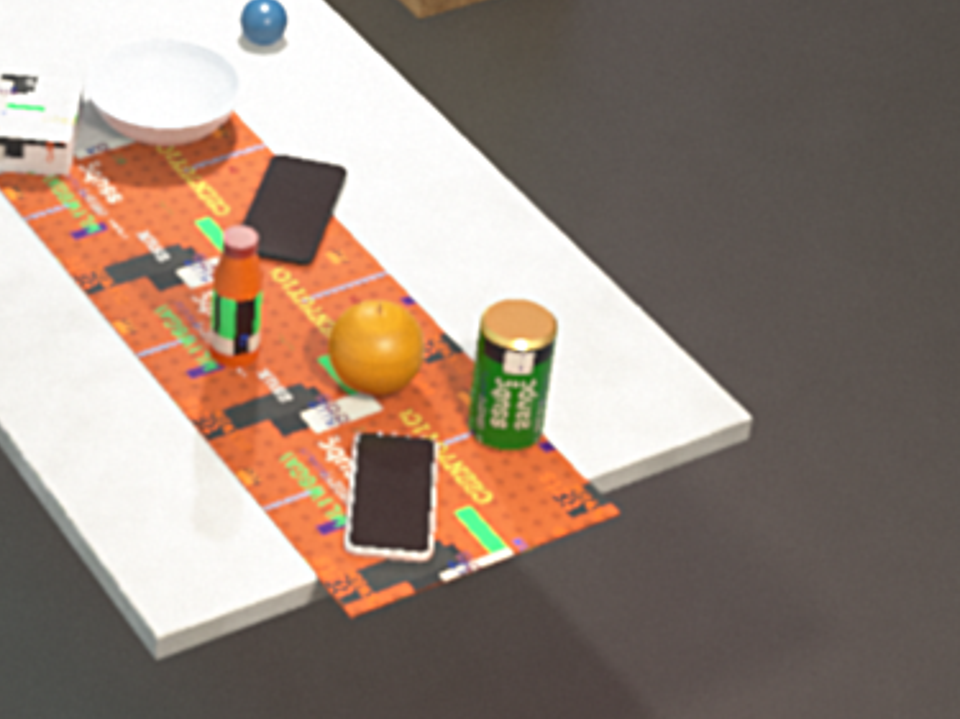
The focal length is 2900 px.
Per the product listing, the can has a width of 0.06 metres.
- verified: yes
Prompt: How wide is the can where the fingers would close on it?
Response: 0.06 metres

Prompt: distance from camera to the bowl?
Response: ~2.78 metres

